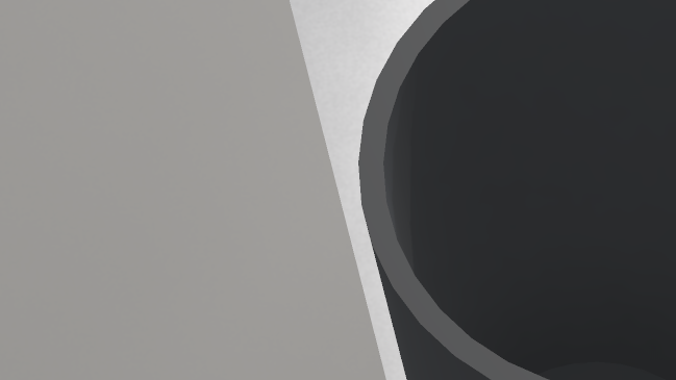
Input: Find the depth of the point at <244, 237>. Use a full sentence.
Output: The distance between the lens and the point at <244, 237> is 54 cm.
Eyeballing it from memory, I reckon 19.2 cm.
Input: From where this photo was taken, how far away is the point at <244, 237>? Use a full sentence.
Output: In camera coordinates, the point at <244, 237> has a depth of 54 cm.
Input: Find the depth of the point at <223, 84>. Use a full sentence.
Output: The camera sees the point at <223, 84> at a depth of 55.2 cm.
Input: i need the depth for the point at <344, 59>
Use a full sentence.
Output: In camera coordinates, the point at <344, 59> has a depth of 55.4 cm.
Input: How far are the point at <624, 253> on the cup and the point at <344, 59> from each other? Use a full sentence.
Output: The vector from the point at <624, 253> on the cup to the point at <344, 59> has a length of 7.4 cm.
